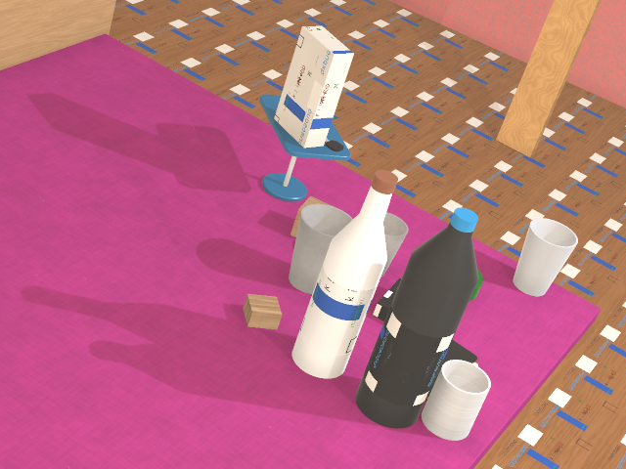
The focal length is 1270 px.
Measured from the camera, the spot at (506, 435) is 2.78 m away.
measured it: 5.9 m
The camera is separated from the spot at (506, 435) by 5.9 m.
